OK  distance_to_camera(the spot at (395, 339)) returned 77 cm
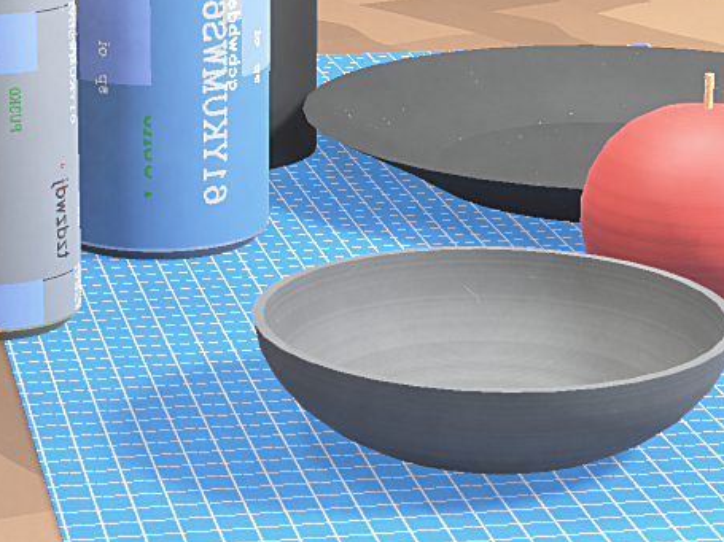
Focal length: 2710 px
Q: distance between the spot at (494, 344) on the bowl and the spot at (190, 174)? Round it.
15 cm
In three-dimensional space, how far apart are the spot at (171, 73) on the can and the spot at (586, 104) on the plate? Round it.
26 cm
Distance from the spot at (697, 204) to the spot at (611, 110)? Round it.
29 cm
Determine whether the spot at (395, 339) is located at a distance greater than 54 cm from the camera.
yep
